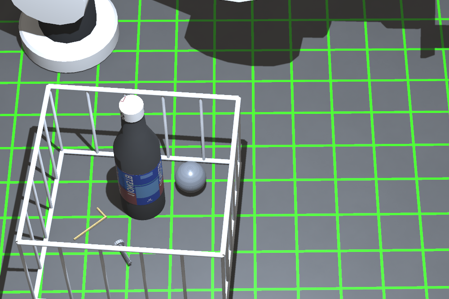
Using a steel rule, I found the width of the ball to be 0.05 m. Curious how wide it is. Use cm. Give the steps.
True span ≈ 5.0 cm, as given
Answer: 5.0 cm
